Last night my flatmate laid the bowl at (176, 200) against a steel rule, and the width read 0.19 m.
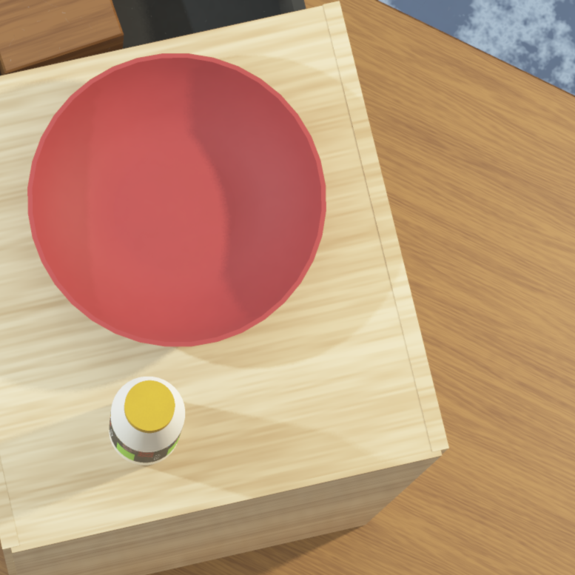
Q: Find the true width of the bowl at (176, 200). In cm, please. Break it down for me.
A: Actual size = 19.0 cm (as stated)
No estimate is needed, so the answer is 19.0 cm.
